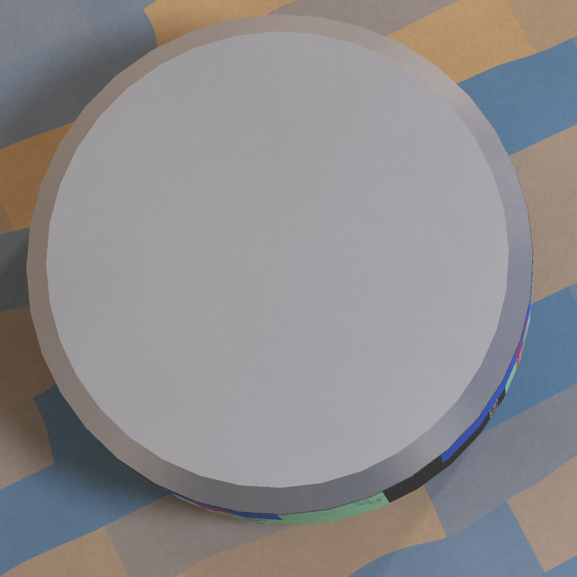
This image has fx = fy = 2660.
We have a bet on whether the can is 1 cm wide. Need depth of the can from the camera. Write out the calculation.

Real size ≈ 8.4 cm
Opposite edges: (27, 254), (531, 284)
Size in the image = sqrt((531 - 27)^2 + (284 - 254)^2) = 505 px
Distance = focal length * real size / size in the image = 2660 * 8.4 / 505 = 44.2 cm
